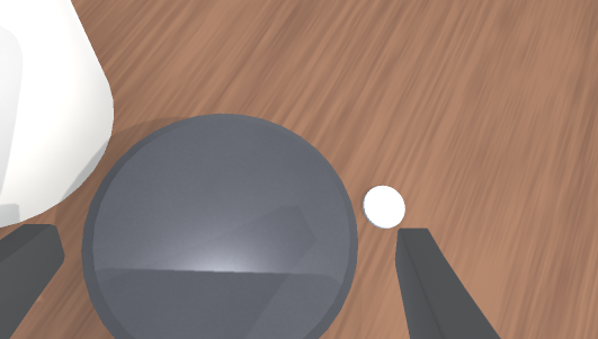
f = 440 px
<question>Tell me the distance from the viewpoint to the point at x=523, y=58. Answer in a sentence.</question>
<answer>Along the camera's viewing axis, the point at x=523, y=58 is 226 millimetres out.</answer>
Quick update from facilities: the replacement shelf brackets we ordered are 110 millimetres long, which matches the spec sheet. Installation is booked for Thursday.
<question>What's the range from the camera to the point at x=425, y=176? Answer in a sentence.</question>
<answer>The camera sees the point at x=425, y=176 at a depth of 194 millimetres.</answer>
